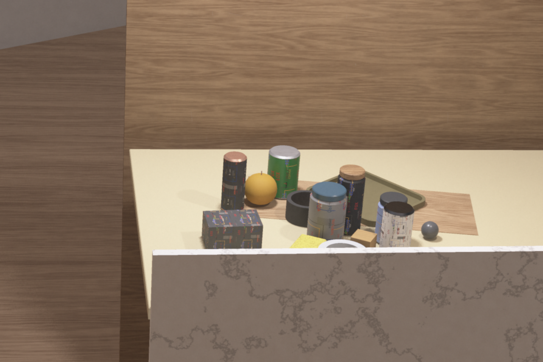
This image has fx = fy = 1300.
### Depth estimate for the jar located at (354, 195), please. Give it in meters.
2.86 meters.

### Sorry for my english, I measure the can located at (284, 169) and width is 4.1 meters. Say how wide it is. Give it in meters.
Roughly 0.07 meters. The 4.1 meters figure must have the wrong number or unit.

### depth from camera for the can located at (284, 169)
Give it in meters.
3.01 meters.

